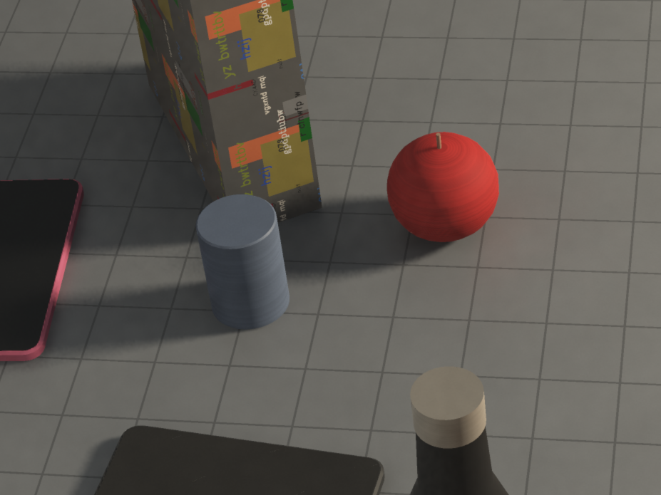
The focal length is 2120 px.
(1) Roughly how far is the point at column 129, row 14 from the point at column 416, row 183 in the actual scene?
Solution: In the real scene, the point at column 129, row 14 and the point at column 416, row 183 are separated by 33.2 centimetres, point to point.
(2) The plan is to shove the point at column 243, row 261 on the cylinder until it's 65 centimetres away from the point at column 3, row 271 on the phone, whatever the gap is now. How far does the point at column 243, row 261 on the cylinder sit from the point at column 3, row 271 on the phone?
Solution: Measured point to point, the point at column 3, row 271 on the phone and the point at column 243, row 261 on the cylinder are 17.1 centimetres apart.
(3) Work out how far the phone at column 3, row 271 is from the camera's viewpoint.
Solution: Relative to the camera, the phone at column 3, row 271 sits at a depth of 128 centimetres.
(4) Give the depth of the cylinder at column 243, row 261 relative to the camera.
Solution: Measured from the camera, the cylinder at column 243, row 261 is 119.6 centimetres away.
